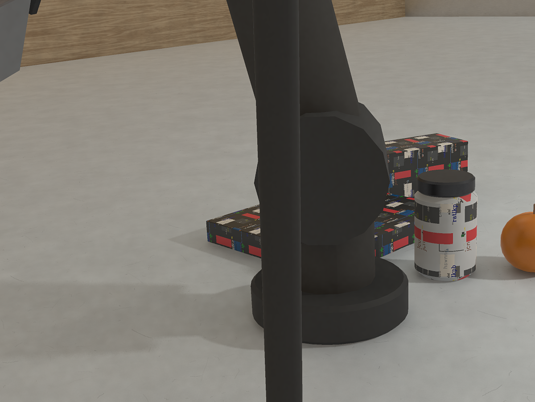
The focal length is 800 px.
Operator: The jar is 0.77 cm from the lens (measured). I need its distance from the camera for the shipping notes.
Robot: It looks closer to 0.77 meters, so I'd double-check that 0.77 cm.
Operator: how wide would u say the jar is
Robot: I'd say 0.06 meters.
